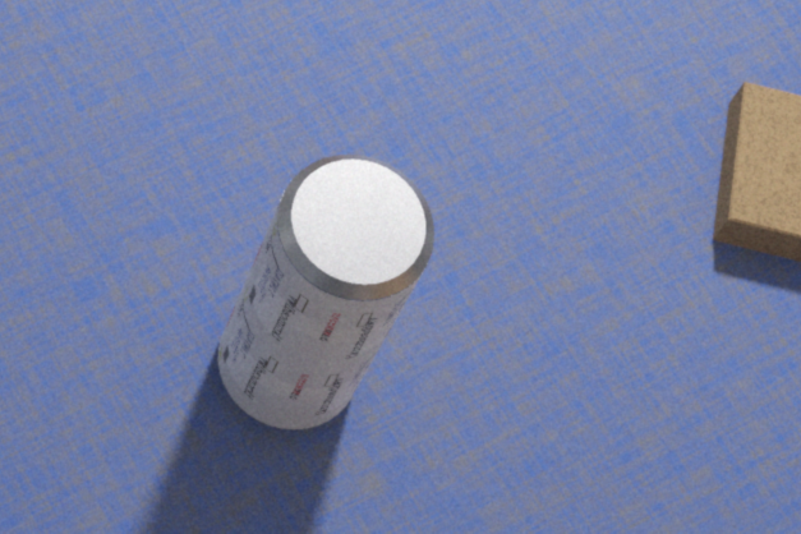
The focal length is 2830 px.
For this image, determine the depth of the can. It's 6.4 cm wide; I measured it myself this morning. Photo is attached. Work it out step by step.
Physical size = 6.4 cm (from the question)
Edges: (253, 262), (393, 322)
Size in the image = √((393 − 253)² + (322 − 262)²) = 152 px
Distance from the camera = focal length × physical size / size in the image = 2830 × 6.4 / 152 = 119.2 cm
